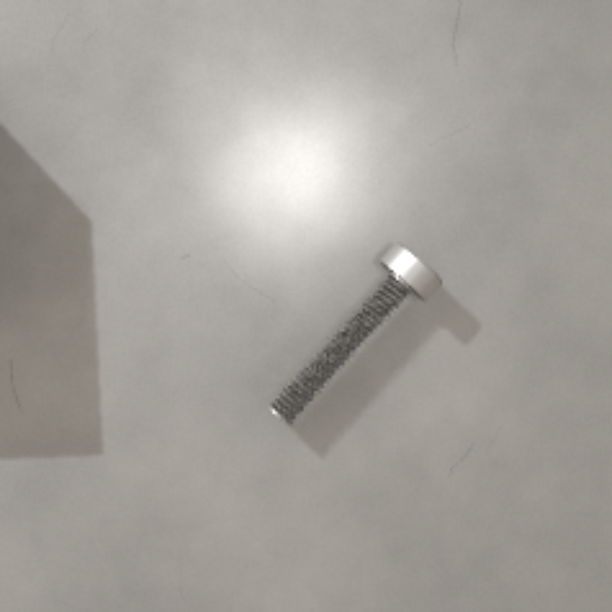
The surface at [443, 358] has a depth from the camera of 13.9 inches.
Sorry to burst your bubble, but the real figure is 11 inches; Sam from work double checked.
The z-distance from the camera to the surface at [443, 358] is 11 inches.
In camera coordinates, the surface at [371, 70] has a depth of 10.6 inches.
